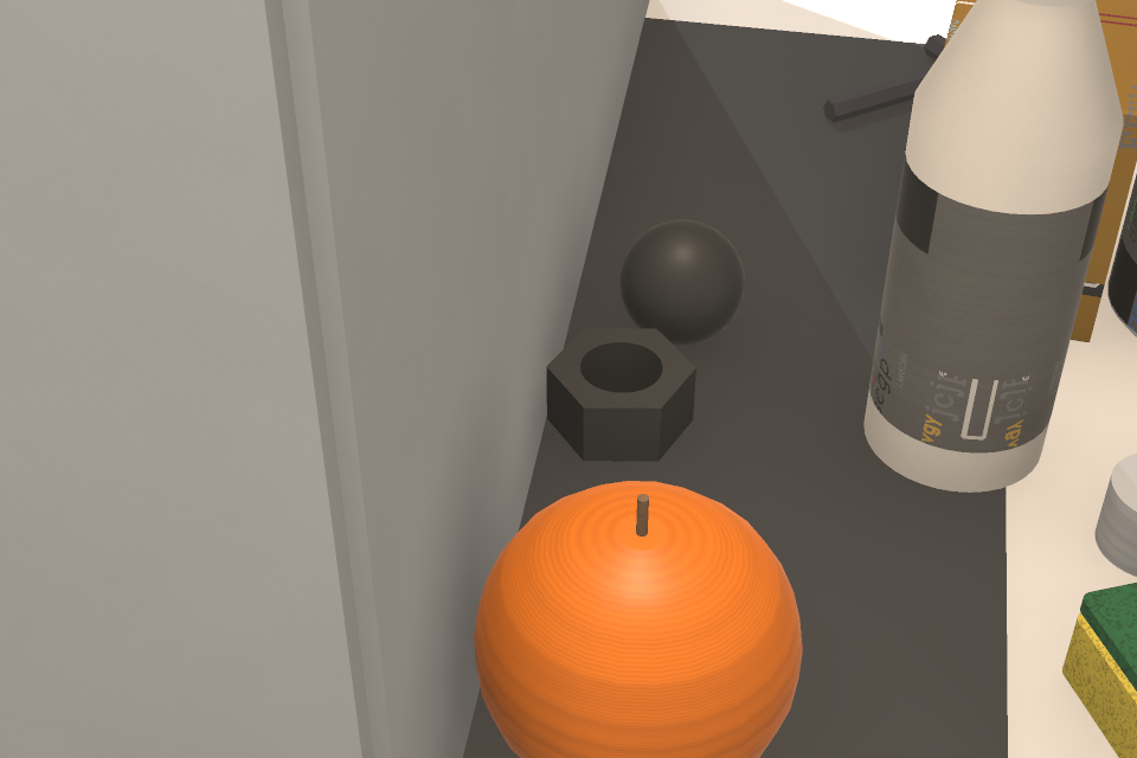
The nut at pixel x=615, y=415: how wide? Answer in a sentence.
The width across the nut at pixel x=615, y=415 works out to 4.3 centimeters.

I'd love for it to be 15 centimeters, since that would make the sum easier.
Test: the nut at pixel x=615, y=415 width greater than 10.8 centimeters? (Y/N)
N

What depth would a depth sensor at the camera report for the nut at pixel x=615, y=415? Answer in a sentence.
The distance from the camera to the nut at pixel x=615, y=415 is 44.4 centimeters.

